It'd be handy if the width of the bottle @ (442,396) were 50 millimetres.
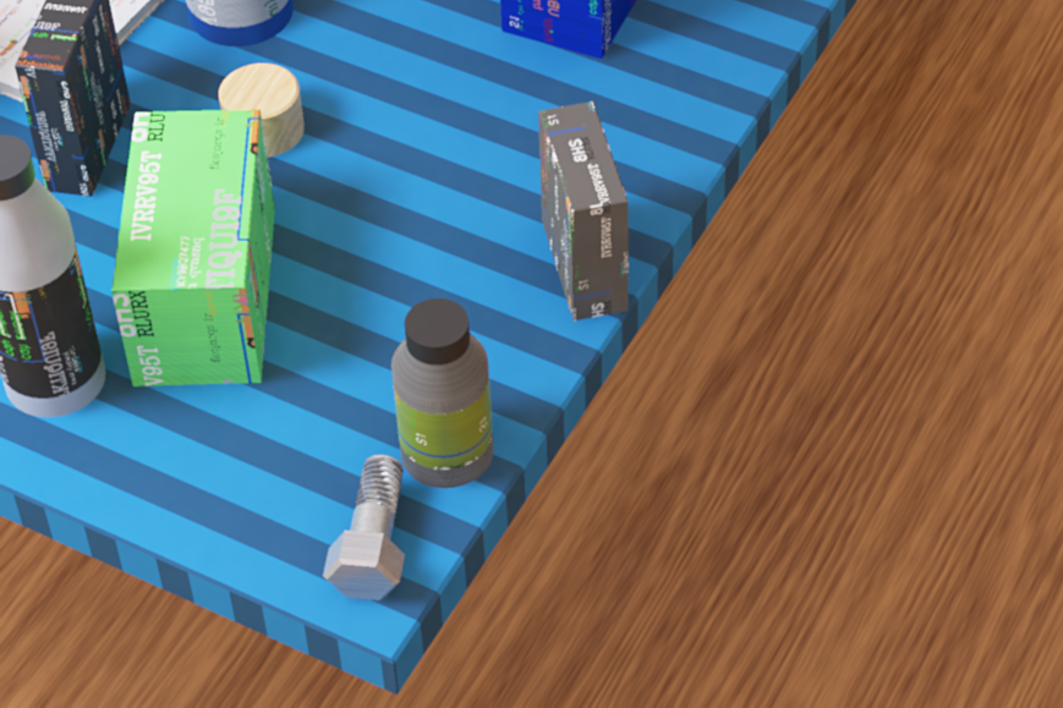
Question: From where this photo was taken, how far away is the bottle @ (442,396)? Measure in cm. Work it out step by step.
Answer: Actual span ~ 4.4 cm
Opposite edges: (395, 397), (489, 388)
Span in the image = sqrt((489 - 395)**2 + (397 - 388)**2) = 94 px
Focal length ~ 2500 px
Depth = focal length * actual span / span in the image = 2500 * 4.4 / 94 = 117.0 cm
